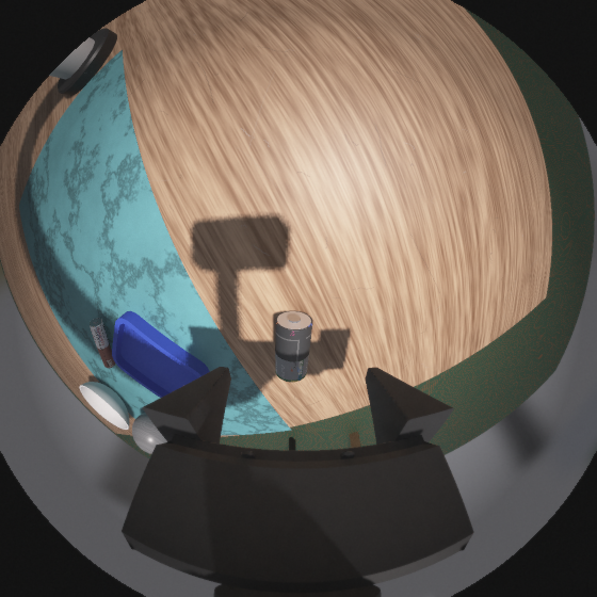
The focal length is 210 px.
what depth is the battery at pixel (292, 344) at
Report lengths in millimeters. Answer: 136
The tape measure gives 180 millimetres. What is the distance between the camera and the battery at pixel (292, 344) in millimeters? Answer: 180
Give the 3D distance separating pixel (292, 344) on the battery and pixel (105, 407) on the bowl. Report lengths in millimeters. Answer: 535
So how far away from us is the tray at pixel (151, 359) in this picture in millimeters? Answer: 236
